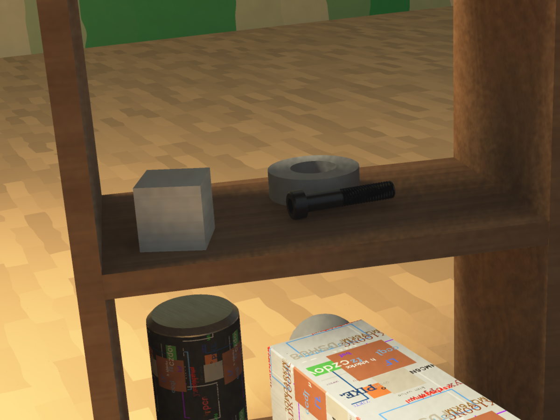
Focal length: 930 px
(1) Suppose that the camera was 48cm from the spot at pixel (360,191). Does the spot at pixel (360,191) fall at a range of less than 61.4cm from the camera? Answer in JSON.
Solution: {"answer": true}
